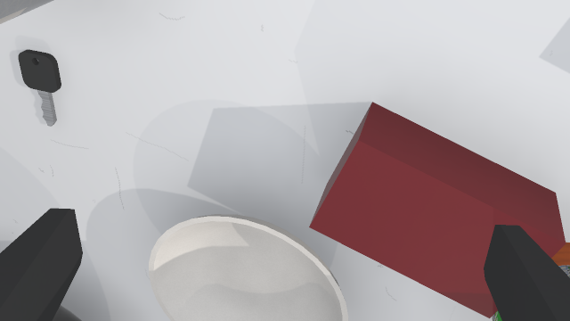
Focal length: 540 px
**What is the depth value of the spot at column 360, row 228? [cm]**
22.5

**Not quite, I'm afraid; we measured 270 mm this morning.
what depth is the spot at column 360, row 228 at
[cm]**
27

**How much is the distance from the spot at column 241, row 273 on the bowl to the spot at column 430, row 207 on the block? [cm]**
15.8

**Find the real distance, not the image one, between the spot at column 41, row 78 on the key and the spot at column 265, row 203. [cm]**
15.5

